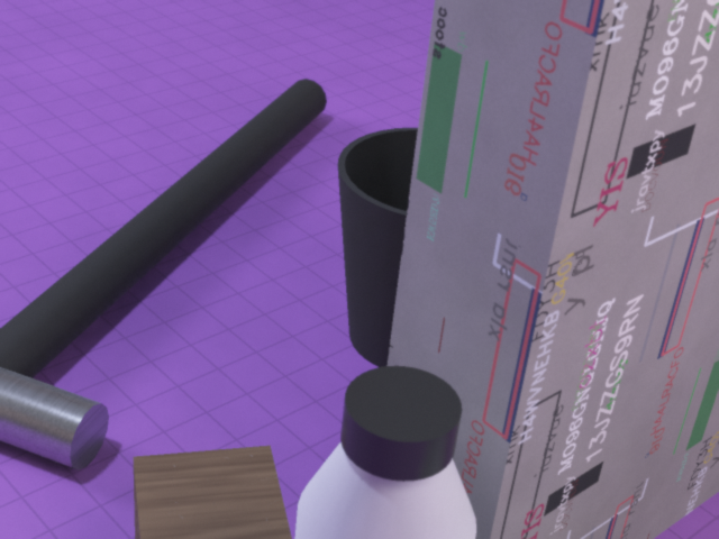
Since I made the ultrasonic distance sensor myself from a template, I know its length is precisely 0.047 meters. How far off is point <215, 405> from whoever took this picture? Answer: About 0.491 meters.
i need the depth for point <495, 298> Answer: Estimated at 0.316 meters.
